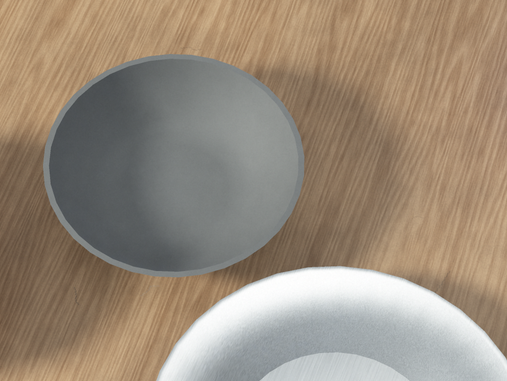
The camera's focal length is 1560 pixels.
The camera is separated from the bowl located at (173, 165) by 812 mm.
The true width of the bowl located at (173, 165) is 130 mm.
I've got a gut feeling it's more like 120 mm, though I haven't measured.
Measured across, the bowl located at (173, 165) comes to 130 mm.
